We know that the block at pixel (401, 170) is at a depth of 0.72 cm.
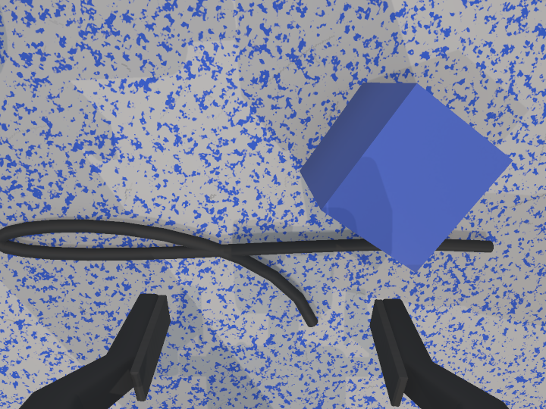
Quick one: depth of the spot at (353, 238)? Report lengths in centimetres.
18.2 cm
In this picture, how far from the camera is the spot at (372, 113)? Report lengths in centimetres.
12.7 cm
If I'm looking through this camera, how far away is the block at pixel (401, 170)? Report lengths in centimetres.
It looks closer to 11.6 cm, so I'd double-check that 0.72 cm.
